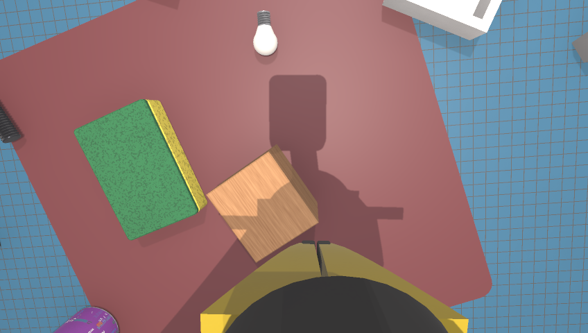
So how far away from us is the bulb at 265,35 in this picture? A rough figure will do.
29 centimetres
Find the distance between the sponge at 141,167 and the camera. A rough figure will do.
30 centimetres
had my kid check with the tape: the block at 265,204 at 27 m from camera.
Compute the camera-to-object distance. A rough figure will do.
It looks closer to 27 centimetres, so I'd double-check that 27 m.
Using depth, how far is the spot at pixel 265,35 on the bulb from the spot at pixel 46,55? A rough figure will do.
22 centimetres
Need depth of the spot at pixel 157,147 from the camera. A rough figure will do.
30 centimetres
